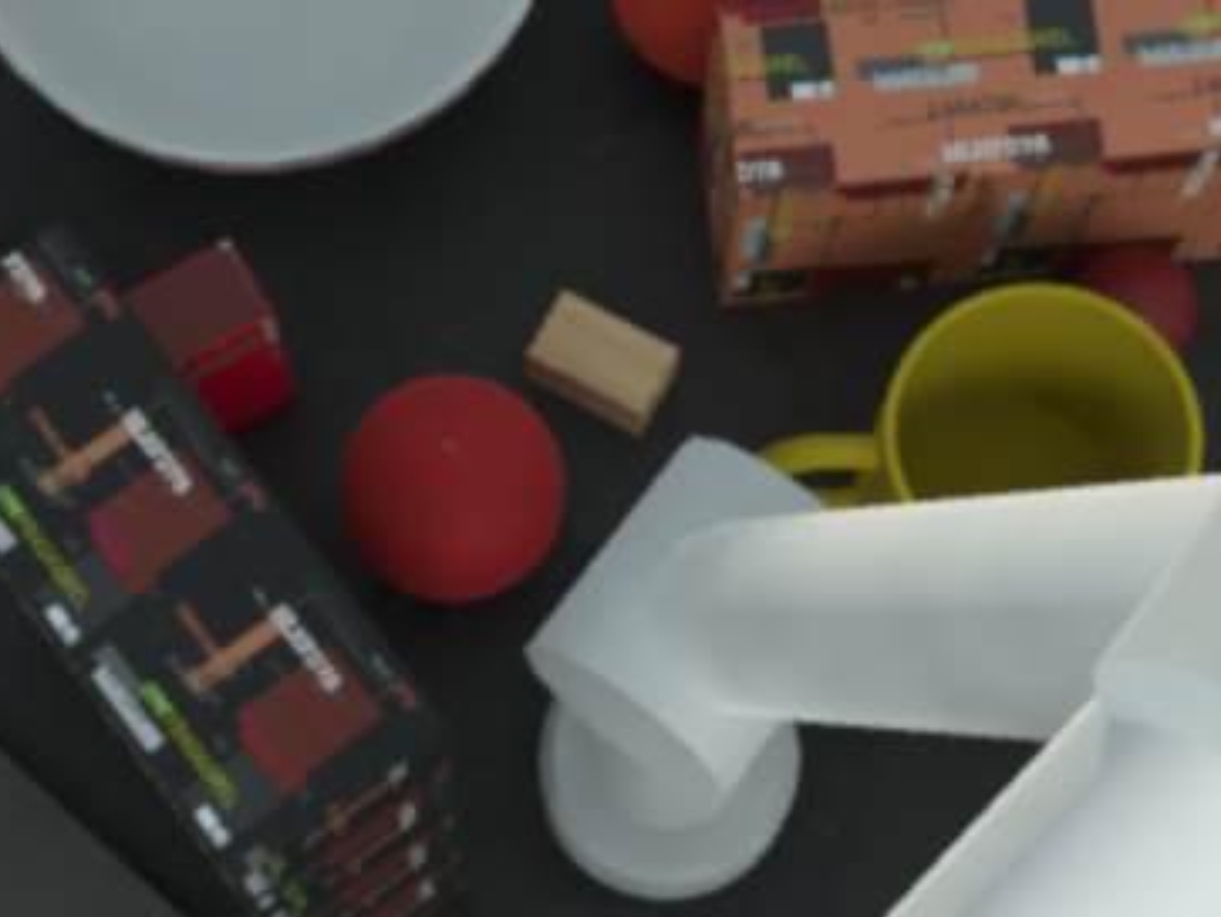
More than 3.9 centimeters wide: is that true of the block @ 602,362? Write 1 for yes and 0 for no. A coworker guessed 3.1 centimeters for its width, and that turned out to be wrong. 0
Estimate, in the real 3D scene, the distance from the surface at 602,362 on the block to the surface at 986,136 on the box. 13.6 centimeters
